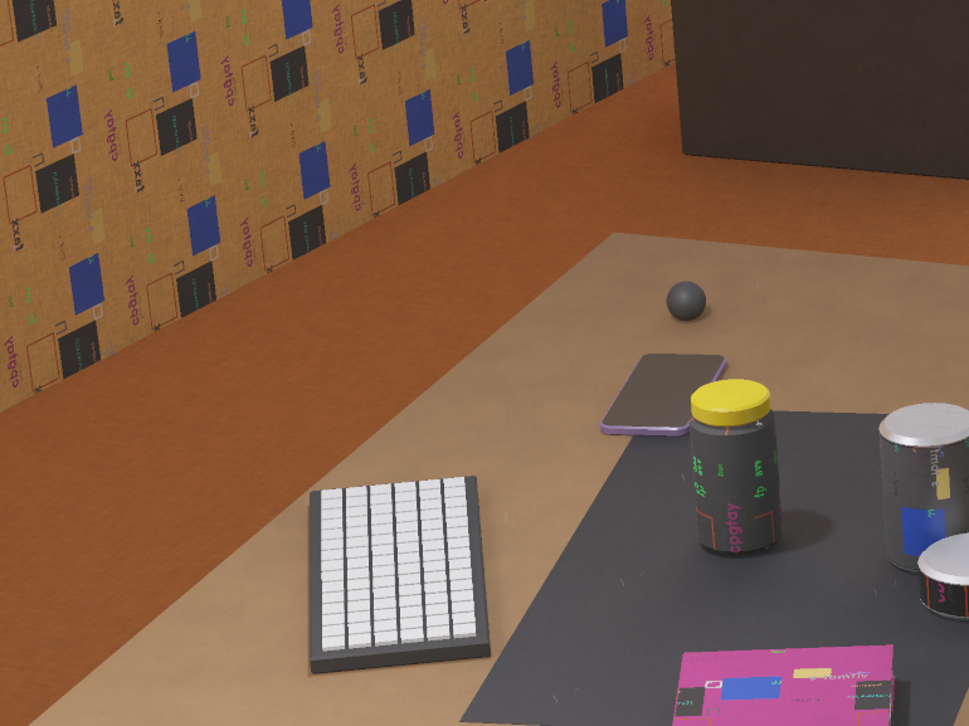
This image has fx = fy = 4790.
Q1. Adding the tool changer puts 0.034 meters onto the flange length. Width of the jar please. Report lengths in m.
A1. 0.06 meters or so.

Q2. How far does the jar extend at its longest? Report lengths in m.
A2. Around 0.13 meters long.

